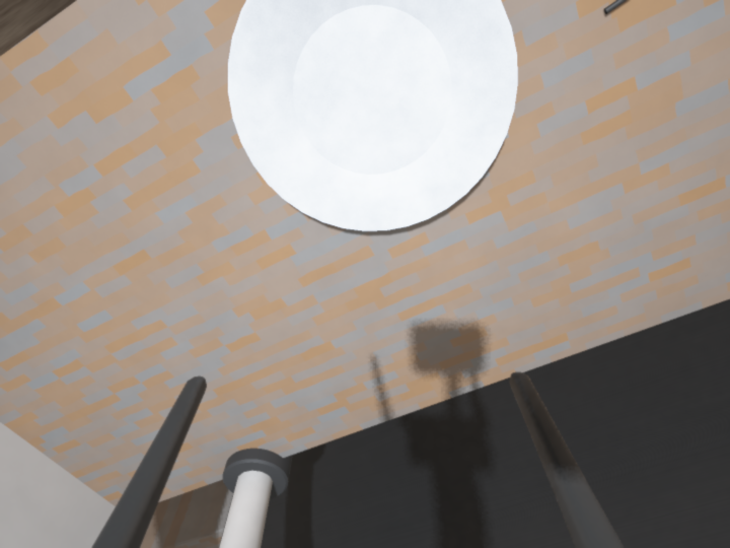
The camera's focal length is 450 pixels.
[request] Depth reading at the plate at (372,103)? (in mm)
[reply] 376mm
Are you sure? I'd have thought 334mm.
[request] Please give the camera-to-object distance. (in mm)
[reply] 376mm
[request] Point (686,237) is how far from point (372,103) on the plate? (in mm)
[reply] 340mm
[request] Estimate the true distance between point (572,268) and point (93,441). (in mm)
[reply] 638mm
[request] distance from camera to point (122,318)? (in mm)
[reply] 495mm
